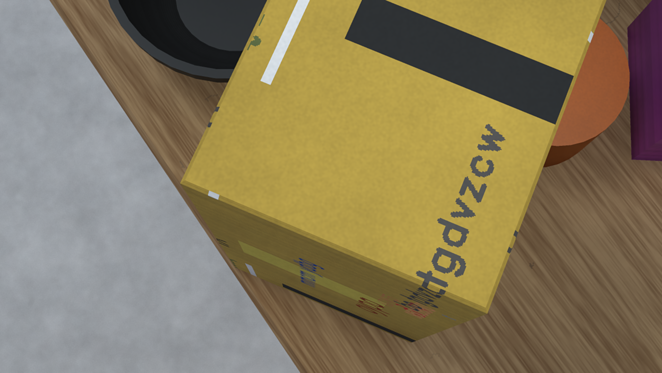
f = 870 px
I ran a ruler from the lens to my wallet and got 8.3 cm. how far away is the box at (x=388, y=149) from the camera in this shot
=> 16.7 cm.
